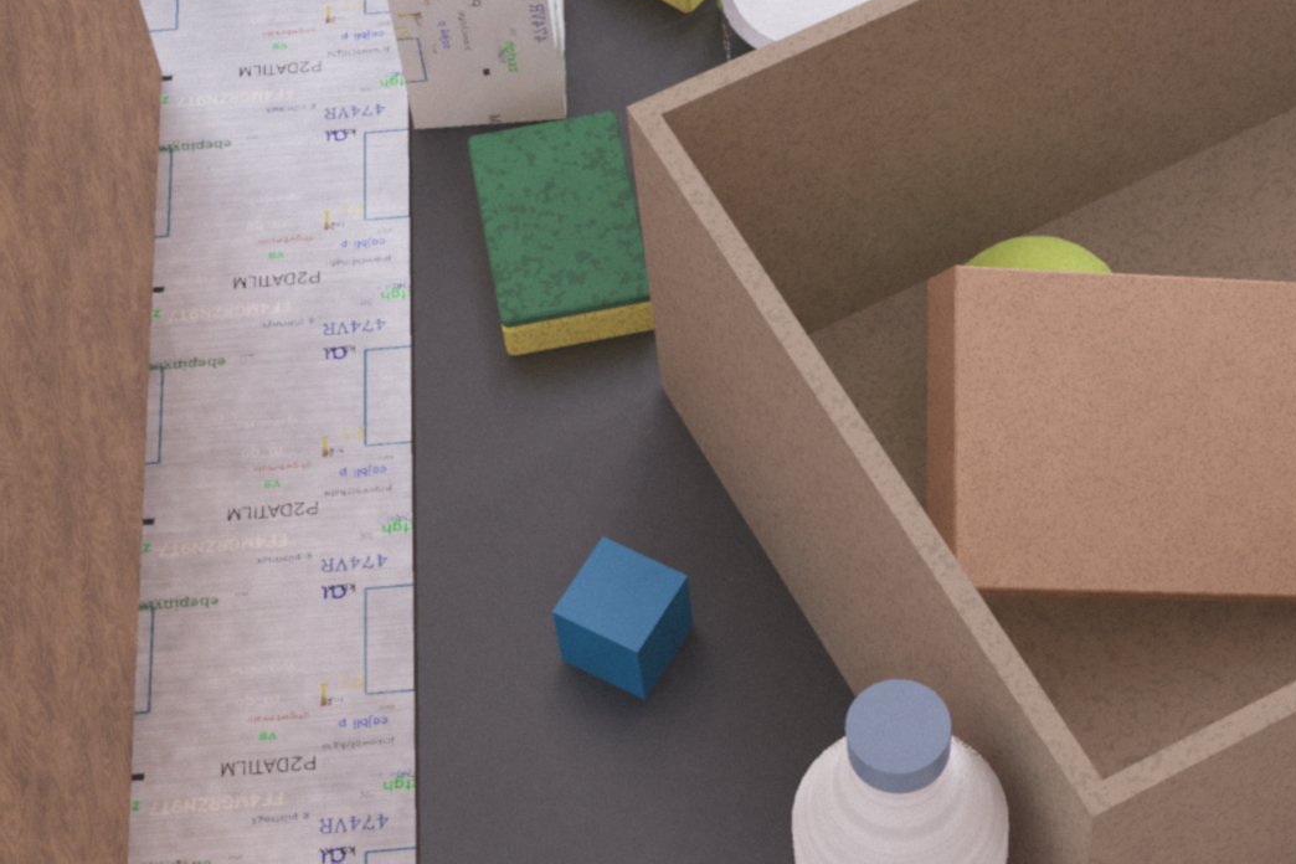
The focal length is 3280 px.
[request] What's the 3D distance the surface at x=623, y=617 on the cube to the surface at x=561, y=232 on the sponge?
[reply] 17.6cm.
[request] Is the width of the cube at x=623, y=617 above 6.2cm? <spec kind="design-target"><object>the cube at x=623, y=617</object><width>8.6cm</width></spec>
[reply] Nope.
